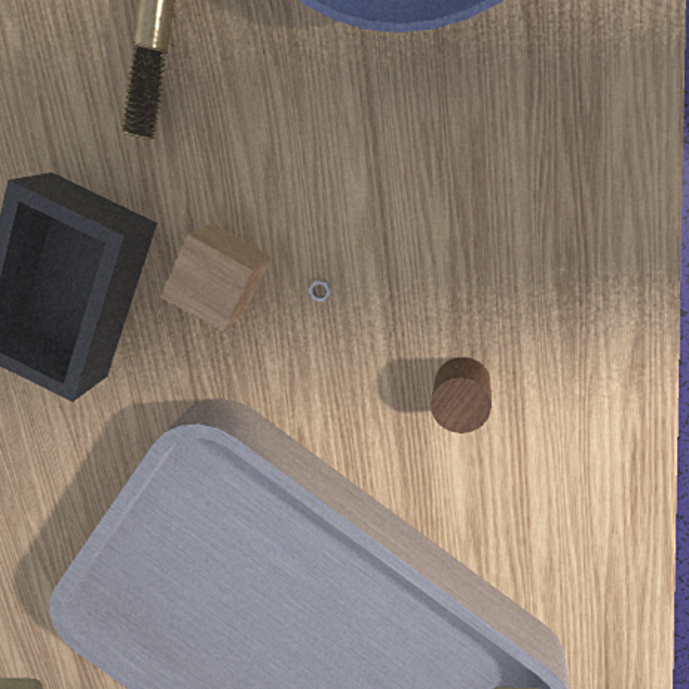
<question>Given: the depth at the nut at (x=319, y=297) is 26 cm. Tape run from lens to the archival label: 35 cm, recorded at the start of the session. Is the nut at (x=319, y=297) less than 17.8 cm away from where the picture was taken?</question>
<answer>no</answer>
